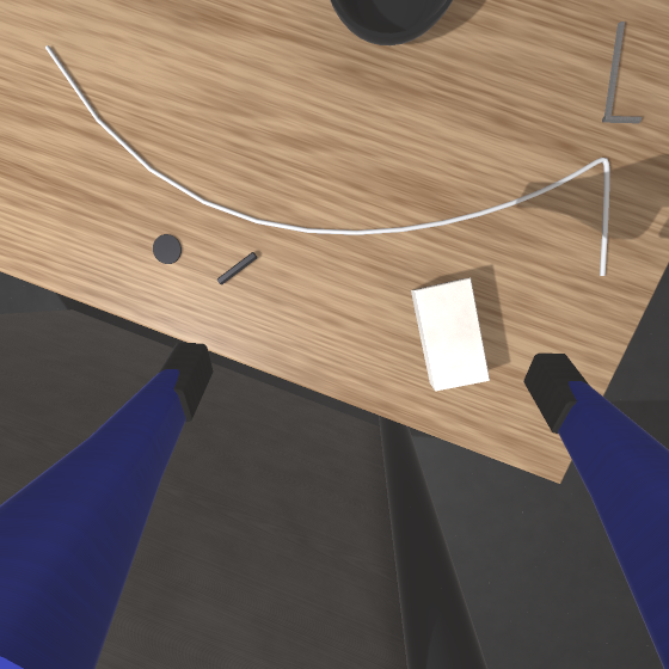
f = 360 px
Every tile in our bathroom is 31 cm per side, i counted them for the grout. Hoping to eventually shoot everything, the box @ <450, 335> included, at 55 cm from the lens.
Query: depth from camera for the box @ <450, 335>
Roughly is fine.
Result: 28 cm
